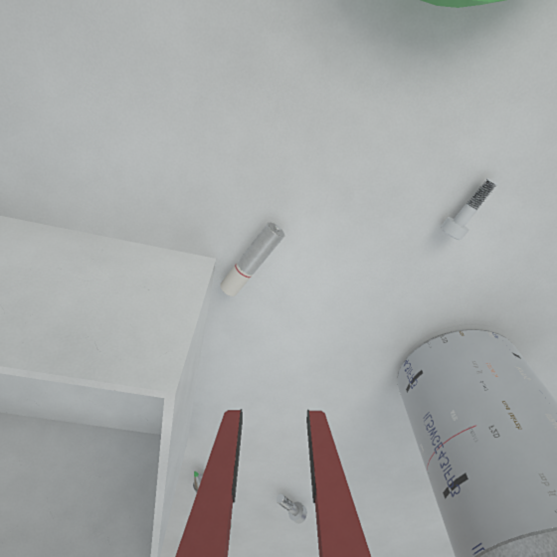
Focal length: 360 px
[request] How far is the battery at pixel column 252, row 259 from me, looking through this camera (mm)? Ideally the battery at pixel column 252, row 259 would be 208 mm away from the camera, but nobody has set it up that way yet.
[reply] about 178 mm
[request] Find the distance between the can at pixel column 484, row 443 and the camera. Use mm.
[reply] about 158 mm
